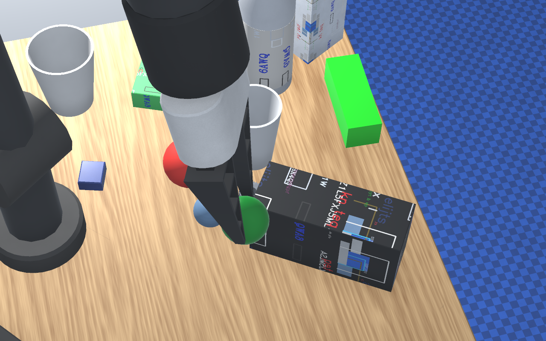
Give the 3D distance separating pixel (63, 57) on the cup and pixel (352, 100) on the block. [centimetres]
37.2 centimetres
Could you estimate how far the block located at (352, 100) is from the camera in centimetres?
127 centimetres
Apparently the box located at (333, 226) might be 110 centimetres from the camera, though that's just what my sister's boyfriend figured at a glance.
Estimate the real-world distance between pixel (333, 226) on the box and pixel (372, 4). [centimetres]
172.6 centimetres
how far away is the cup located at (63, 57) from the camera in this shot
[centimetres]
129.4 centimetres
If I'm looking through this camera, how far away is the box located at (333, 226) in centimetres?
110.1 centimetres
